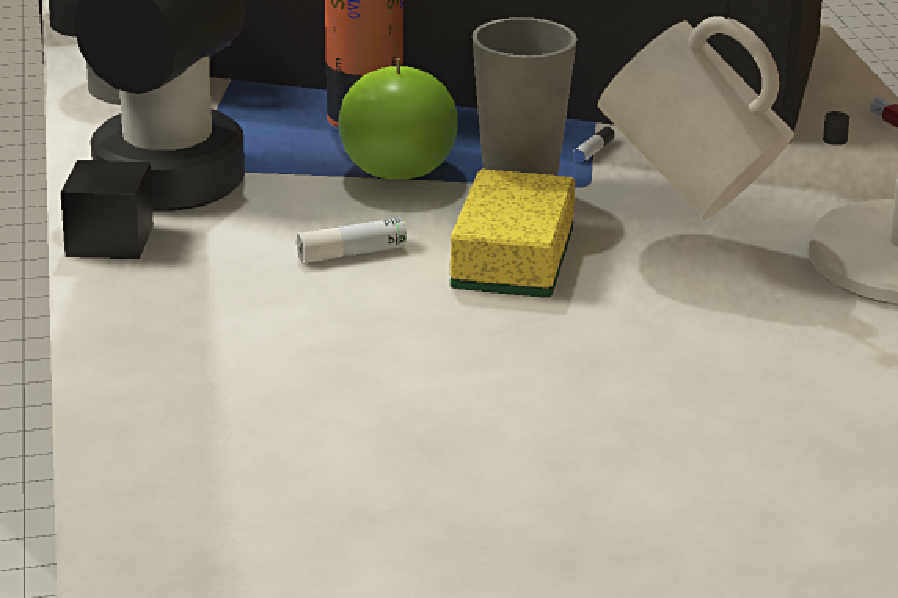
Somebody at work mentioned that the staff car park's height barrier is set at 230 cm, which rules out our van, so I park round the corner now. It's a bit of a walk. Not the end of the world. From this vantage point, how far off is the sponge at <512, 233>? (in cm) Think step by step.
Actual span ≈ 6.8 cm
Opposite edges: (456, 227), (569, 238)
Apparent span = √((569 − 456)² + (238 − 227)²) = 114 px
Focal length ≈ 2020 px
Distance = focal length × actual span ÷ apparent span = 2020 × 6.8 ÷ 114 = 120.5 cm
